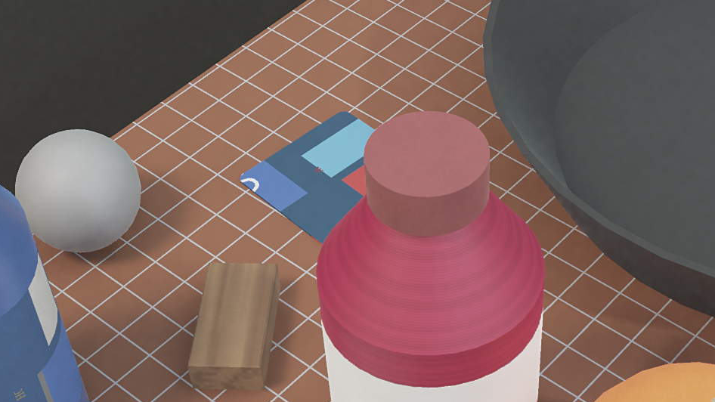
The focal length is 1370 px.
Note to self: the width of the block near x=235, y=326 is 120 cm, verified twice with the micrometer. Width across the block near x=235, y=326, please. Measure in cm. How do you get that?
120 cm can't be right, so I'll go by the picture.
Distance ≈ 44.8 cm
Endpoints: (197, 320), (273, 332)
Size in pixels = √((273 − 197)² + (332 − 320)²) = 77 px
Actual size = distance × size in pixels / focal length = 44.8 × 77 / 1370 = 2.5 cm
